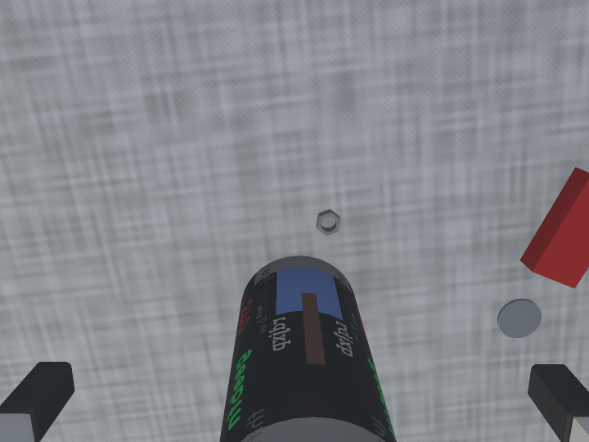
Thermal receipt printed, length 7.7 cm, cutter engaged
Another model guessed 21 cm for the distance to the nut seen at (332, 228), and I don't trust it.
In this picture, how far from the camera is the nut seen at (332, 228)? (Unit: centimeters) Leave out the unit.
23
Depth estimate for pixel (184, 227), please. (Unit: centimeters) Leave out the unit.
23
